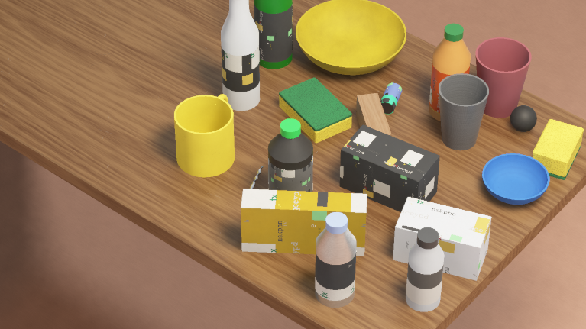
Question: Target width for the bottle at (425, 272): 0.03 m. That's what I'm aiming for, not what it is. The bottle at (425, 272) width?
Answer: 0.05 m

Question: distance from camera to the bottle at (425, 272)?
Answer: 2.23 m

